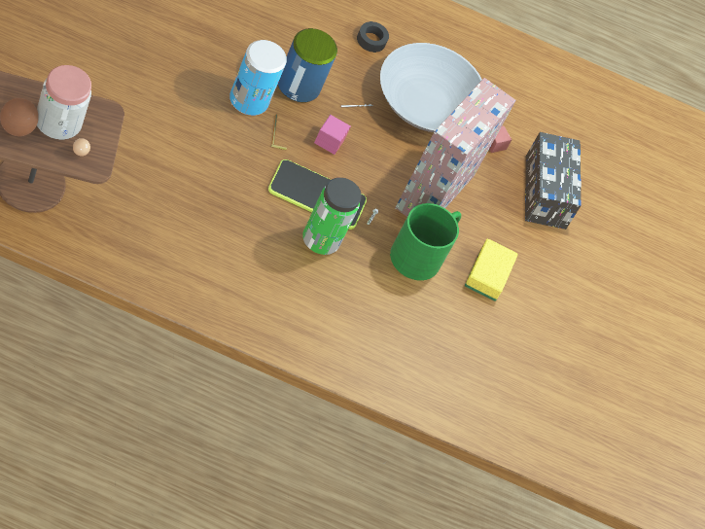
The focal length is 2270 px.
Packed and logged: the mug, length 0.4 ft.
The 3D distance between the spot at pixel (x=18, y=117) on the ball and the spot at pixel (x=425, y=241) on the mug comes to 2.3 ft.
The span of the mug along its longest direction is 0.4 ft.
